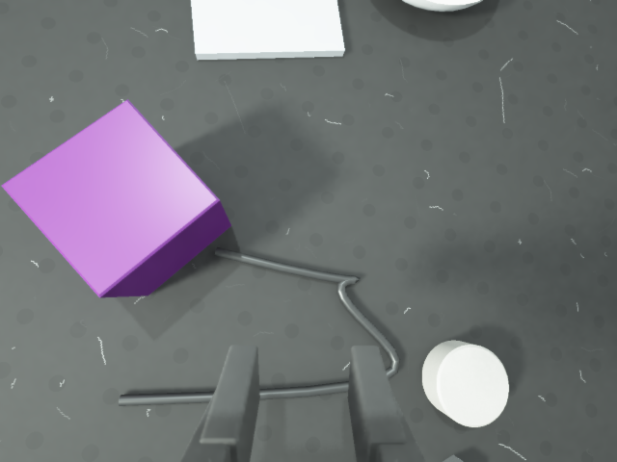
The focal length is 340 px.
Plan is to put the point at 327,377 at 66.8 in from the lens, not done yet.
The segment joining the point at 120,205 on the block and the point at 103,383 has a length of 4.3 in.
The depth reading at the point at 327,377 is 8 in.
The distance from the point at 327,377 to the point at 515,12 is 12.2 in.
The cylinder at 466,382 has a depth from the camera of 7.6 in.
